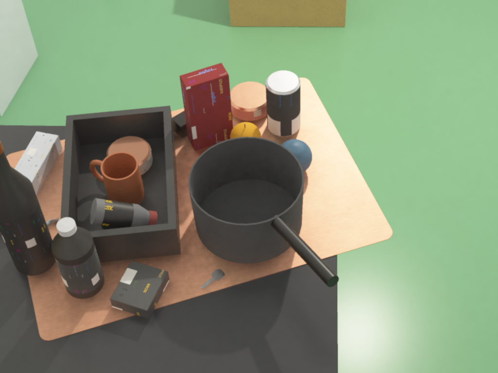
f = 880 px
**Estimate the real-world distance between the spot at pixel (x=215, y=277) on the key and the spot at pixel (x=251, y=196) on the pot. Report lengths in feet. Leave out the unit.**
0.6

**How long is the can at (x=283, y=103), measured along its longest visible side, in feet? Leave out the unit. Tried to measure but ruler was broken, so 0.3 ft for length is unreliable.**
0.4

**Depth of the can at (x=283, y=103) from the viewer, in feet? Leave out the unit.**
5.4

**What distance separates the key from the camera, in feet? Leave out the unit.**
5

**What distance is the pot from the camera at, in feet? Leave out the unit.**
5.4

